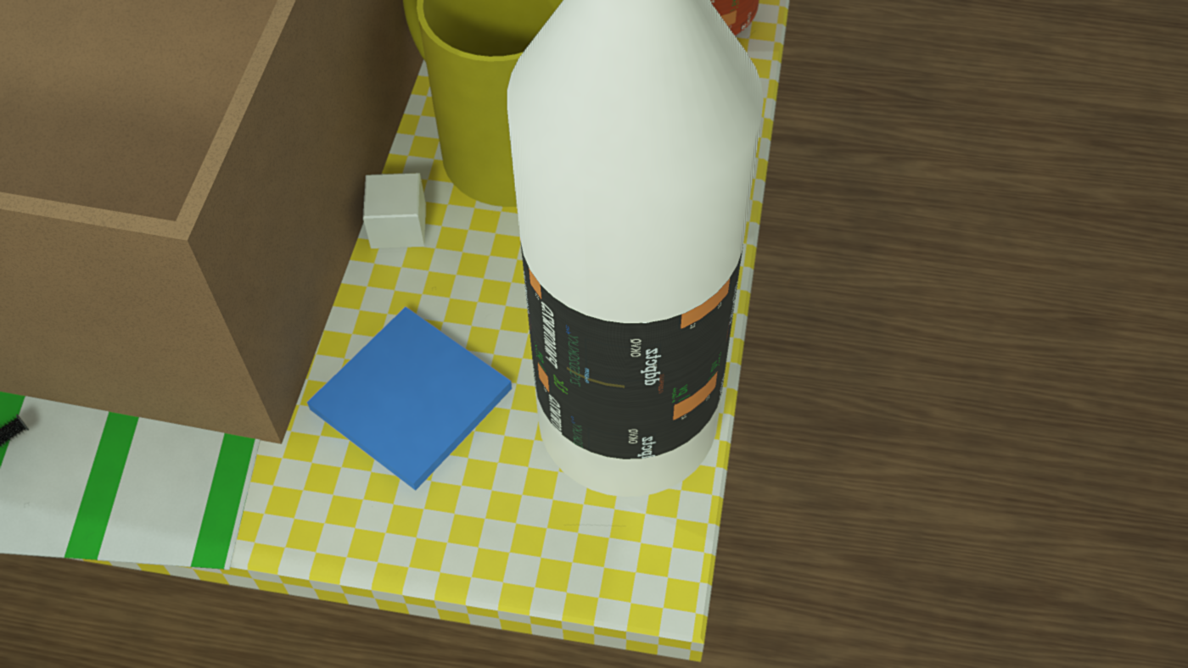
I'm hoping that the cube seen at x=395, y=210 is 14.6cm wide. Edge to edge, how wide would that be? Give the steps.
Depth ≈ 68.9 cm
Edge pixels: (363, 212), (425, 209)
Span in pixels = sqrt((425 - 363)^2 + (212 - 209)^2) = 62 px
Focal length ≈ 1330 px
True span = depth * span in pixels / focal length = 68.9 * 62 / 1330 = 3.2 cm
